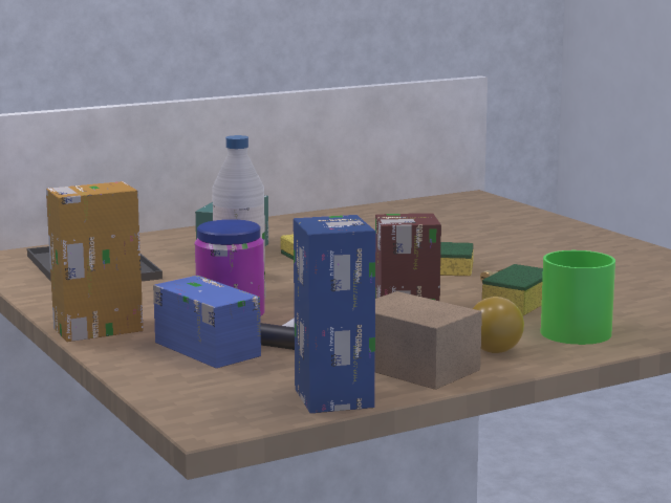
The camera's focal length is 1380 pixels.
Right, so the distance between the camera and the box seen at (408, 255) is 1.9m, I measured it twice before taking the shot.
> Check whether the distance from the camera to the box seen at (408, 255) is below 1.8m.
No.
